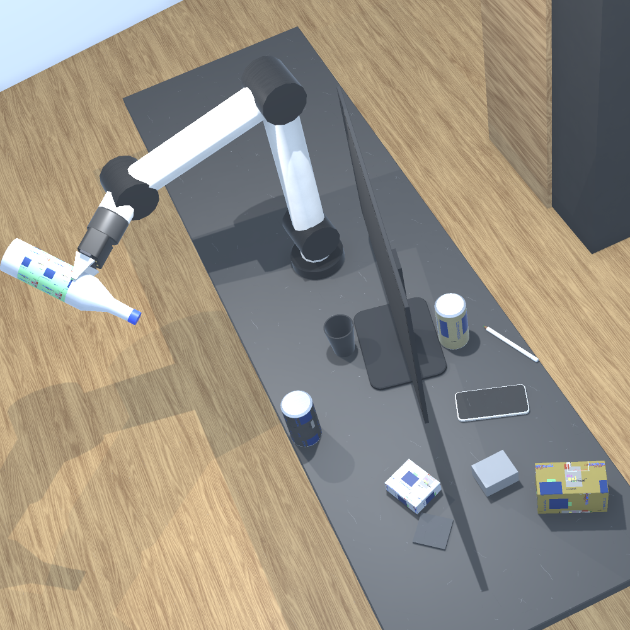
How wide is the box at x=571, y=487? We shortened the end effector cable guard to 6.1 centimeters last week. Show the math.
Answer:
Distance ≈ 201.4 cm
Opposite edges: (536, 488), (607, 486)
Apparent size = √((607 - 536)² + (488 - 486)²) = 71 px
Focal length ≈ 1080 px
Physical size = distance · apparent size / focal length = 201.4 · 71 / 1080 = 13.2 cm
